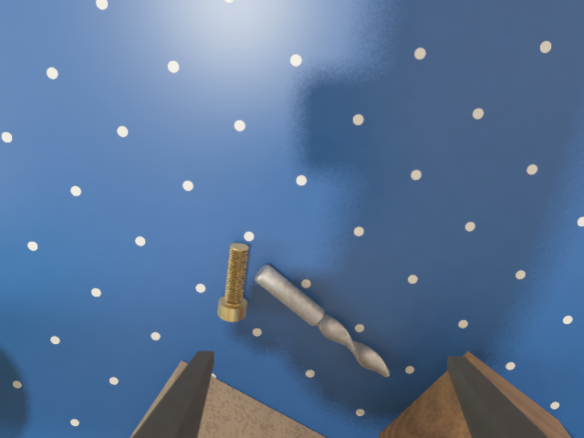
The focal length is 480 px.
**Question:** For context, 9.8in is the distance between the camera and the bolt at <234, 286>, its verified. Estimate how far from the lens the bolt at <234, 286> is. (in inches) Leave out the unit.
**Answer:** 9.8

